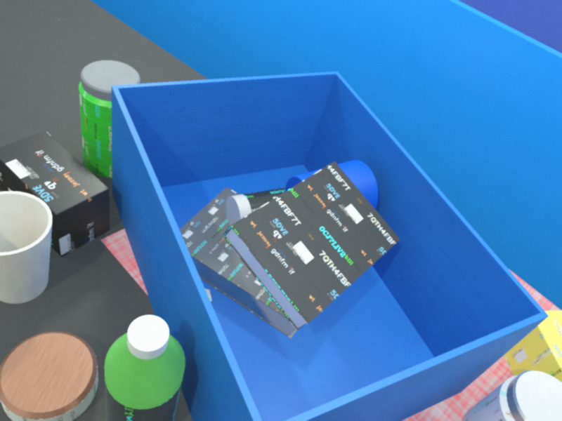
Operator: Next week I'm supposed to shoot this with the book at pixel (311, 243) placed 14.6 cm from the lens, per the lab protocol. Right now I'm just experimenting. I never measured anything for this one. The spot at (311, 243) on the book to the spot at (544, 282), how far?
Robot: About 76.8 cm apart.
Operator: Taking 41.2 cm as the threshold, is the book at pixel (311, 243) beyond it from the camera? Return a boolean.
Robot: True
